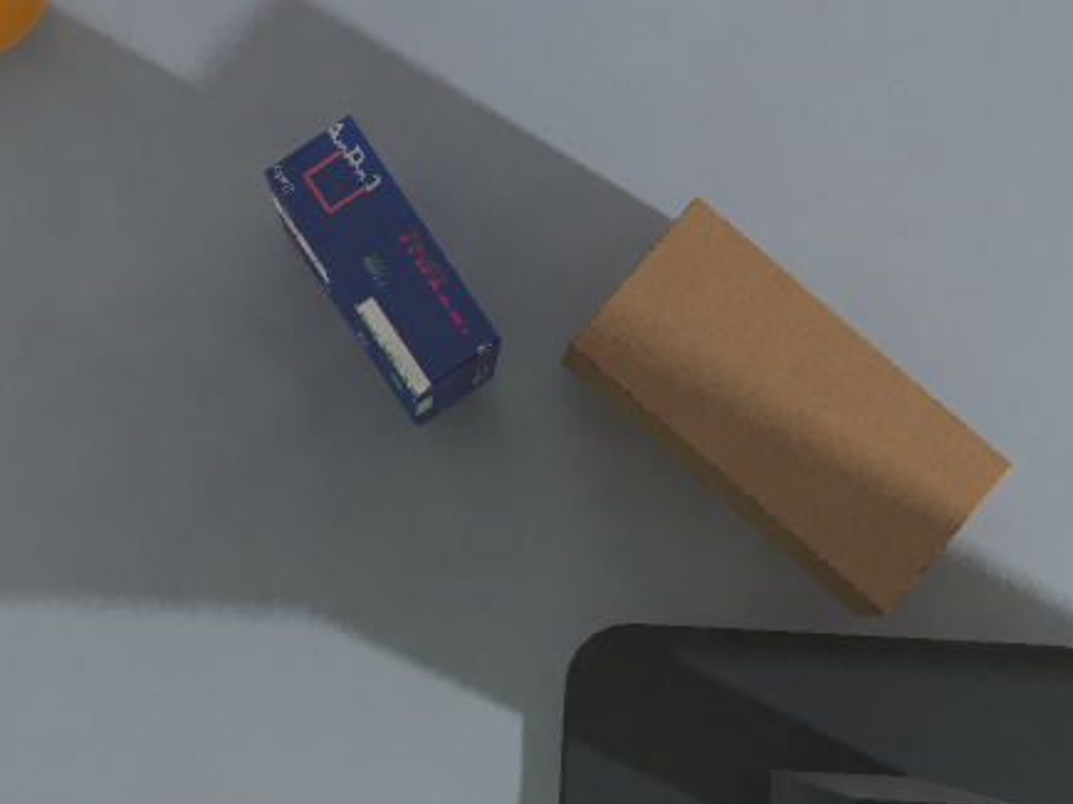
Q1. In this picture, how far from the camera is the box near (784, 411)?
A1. Looks like 1.3 meters.

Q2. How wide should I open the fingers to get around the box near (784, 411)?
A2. It's about 0.08 meters across.

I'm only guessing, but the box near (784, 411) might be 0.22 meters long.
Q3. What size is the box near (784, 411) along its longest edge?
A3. Roughly 0.15 meters at its longest.

